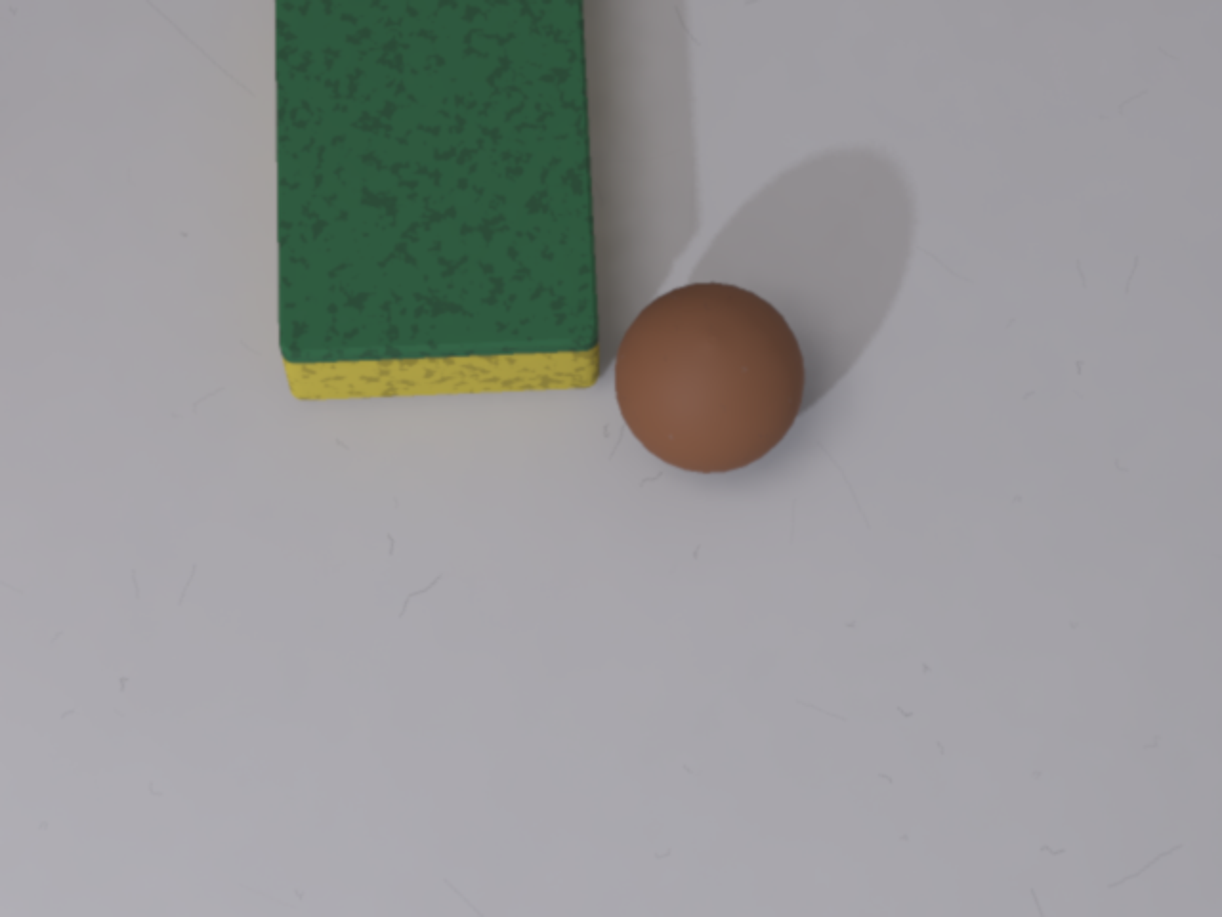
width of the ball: 0.039 meters
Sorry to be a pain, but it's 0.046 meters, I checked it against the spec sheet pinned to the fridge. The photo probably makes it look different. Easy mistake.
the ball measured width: 0.046 meters
